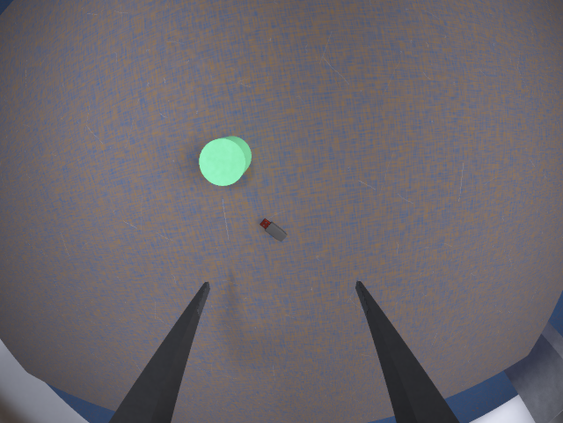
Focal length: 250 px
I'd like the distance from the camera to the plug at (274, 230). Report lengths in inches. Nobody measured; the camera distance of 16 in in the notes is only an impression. 9.2
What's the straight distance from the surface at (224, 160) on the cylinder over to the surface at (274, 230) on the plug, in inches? 3.3
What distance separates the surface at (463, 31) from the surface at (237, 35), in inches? 9
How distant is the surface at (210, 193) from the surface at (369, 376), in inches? 14.4
